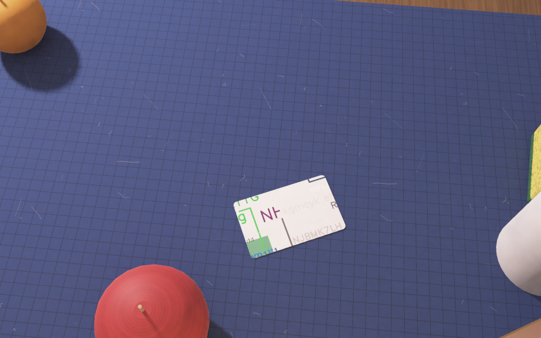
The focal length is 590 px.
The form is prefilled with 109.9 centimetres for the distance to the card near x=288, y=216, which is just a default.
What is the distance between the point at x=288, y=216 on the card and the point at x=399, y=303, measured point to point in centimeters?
11.7 centimetres
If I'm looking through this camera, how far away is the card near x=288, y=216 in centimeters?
51.1 centimetres
